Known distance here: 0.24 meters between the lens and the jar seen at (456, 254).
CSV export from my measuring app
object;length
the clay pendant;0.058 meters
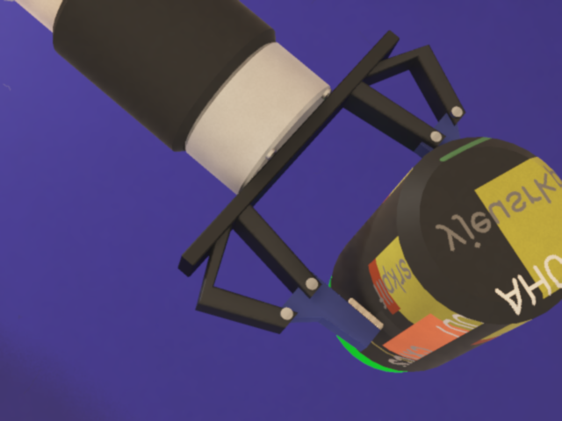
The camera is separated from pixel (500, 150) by 0.251 meters.
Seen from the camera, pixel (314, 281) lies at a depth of 0.273 meters.
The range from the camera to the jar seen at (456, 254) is 0.24 meters.
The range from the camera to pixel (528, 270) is 0.242 meters.
